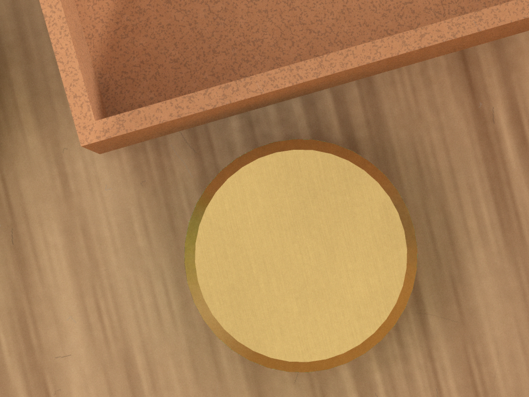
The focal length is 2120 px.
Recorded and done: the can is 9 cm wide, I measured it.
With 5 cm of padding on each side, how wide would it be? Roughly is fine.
That comes to 19 cm.
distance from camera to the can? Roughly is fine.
The camera depth at the can is 82 cm.
